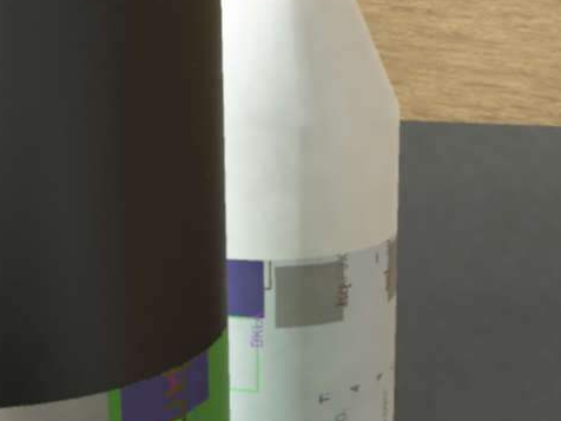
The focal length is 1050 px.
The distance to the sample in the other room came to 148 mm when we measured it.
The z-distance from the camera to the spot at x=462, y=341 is 639 mm.
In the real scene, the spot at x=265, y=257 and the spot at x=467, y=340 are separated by 387 mm, point to point.
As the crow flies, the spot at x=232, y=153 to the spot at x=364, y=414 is 86 mm.
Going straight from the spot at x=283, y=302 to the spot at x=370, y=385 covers 41 mm.
